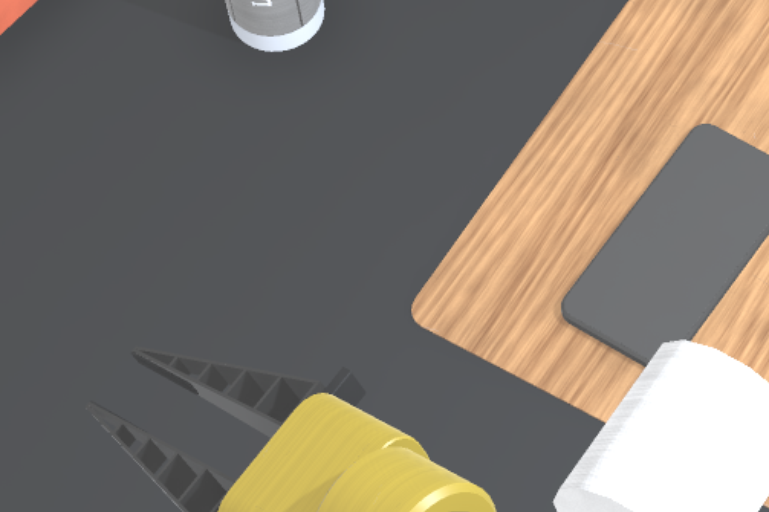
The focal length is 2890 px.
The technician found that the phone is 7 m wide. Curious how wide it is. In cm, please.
Roughly 7 centimeters. The 7 m figure must have the wrong number or unit.

